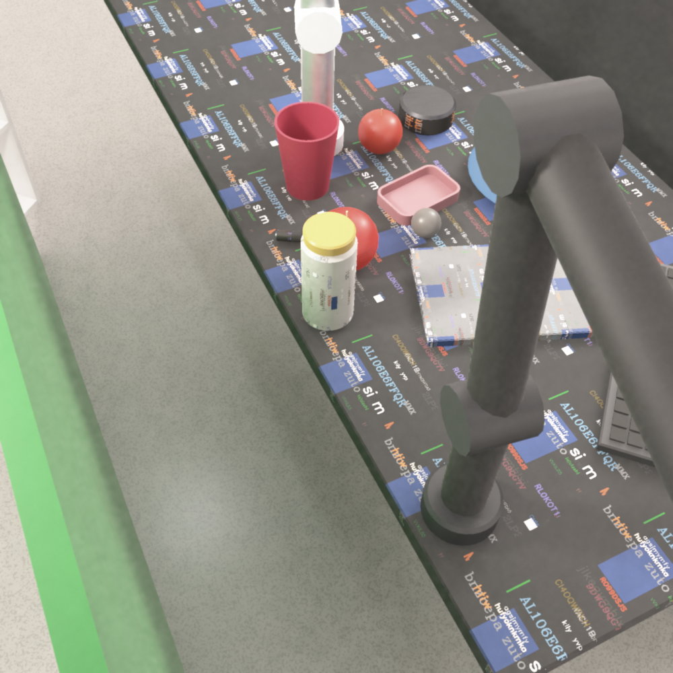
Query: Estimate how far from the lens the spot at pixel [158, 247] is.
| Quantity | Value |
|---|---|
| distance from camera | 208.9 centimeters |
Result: 208.9 centimeters.
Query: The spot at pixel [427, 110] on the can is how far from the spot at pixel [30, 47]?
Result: 197.8 centimeters.
